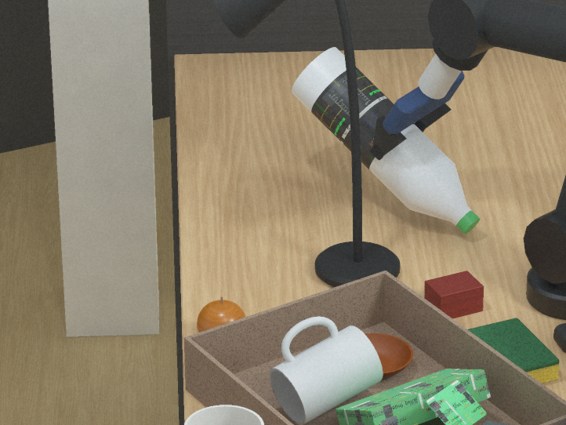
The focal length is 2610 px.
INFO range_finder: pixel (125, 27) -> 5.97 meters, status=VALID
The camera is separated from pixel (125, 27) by 5.97 meters.
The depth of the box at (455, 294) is 4.13 meters.
